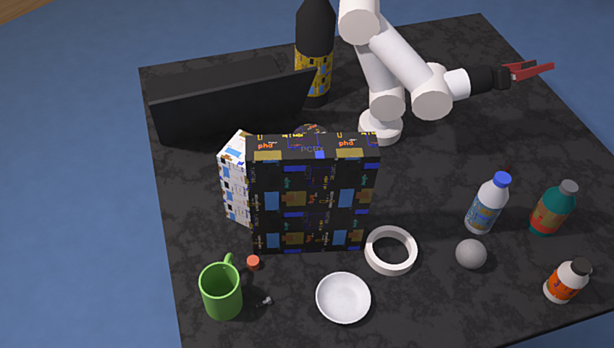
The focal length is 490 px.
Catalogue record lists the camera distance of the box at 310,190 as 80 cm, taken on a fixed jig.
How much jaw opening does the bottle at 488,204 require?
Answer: 5.3 cm
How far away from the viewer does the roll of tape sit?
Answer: 97.7 cm
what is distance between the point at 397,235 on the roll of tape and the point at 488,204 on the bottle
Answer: 18.4 cm
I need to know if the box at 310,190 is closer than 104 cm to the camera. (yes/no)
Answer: yes
